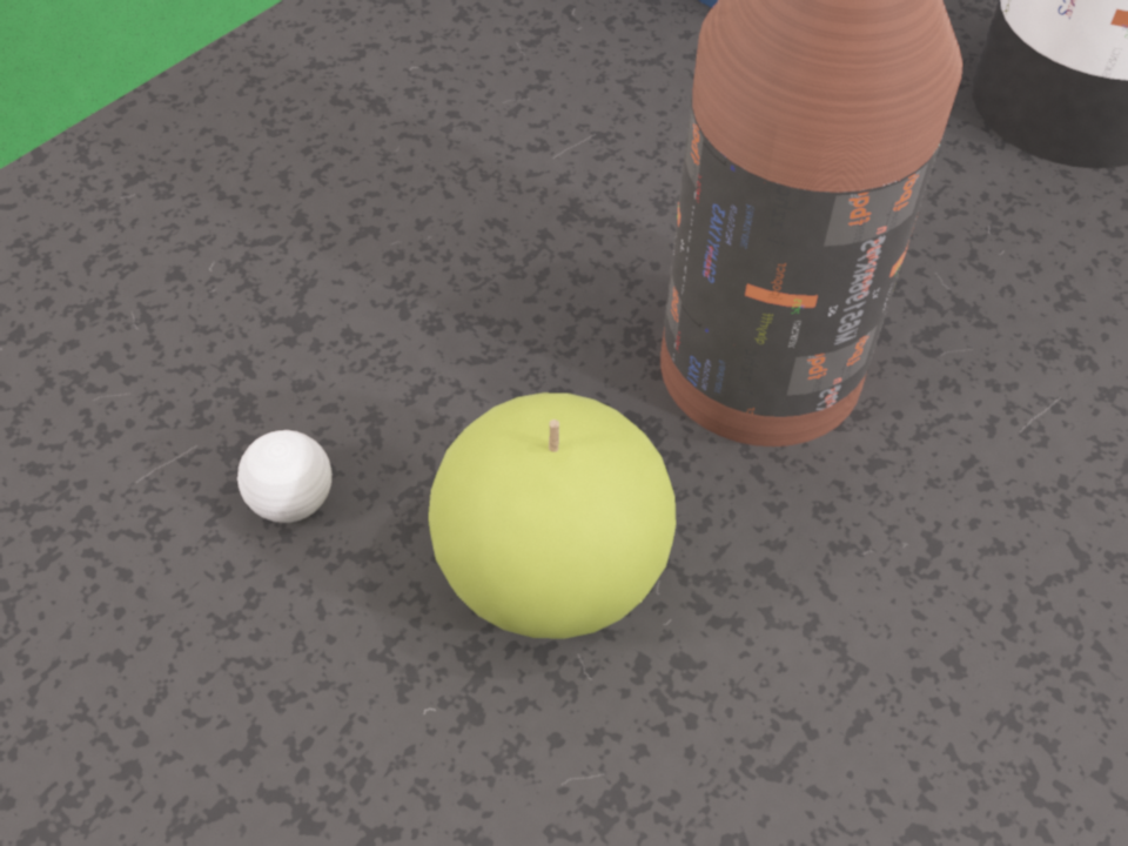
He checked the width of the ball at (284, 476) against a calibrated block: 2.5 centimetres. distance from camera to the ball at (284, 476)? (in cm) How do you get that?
Actual size = 2.5 cm (given)
Endpoints: (239, 477), (330, 477)
Apparent size = 330 - 239 = 91 px
Focal length ≈ 1310 px
Distance from the camera = focal length · actual size / apparent size = 1310 · 2.5 / 91 = 36.0 cm
